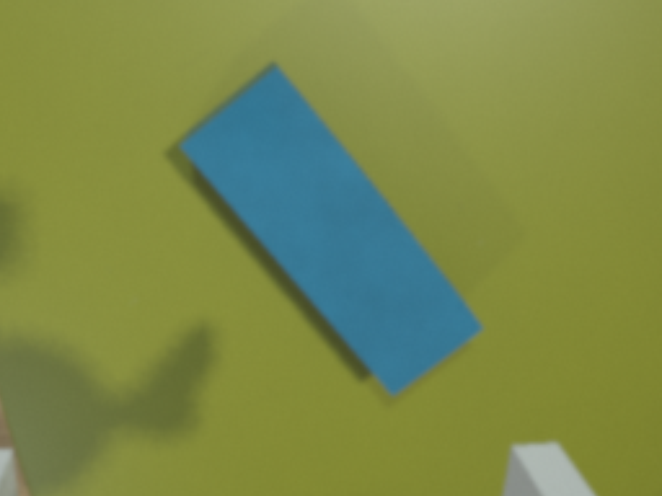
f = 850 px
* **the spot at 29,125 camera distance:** 38 centimeters
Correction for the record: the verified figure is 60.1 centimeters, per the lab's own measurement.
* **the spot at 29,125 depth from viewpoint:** 60.1 centimeters
